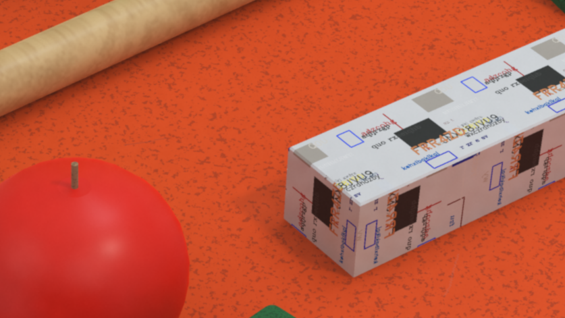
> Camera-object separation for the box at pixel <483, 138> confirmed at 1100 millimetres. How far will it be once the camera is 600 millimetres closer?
500 millimetres
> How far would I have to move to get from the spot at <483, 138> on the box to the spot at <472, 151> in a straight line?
12 millimetres
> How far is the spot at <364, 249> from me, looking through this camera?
1076 millimetres
